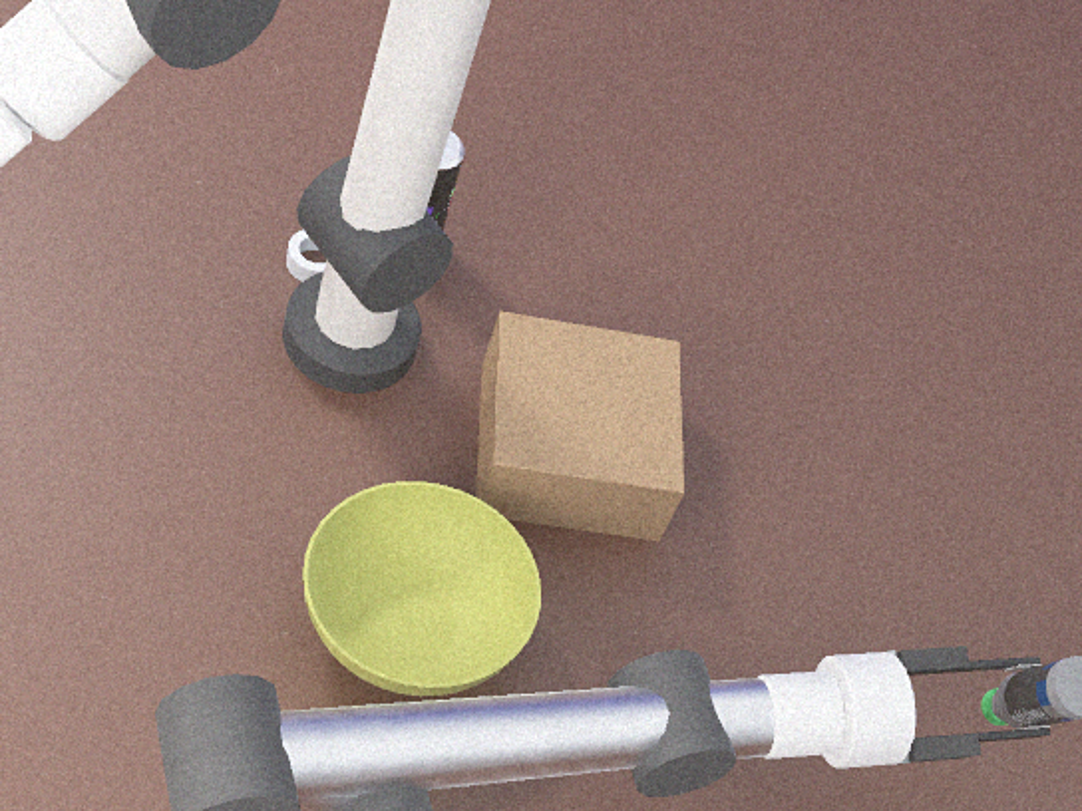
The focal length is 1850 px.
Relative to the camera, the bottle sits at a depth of 1.37 m.
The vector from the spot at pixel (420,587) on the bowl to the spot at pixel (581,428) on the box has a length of 0.19 m.
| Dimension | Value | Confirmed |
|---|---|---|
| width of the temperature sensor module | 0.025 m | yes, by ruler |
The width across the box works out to 0.17 m.
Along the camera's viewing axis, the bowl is 1.5 m out.
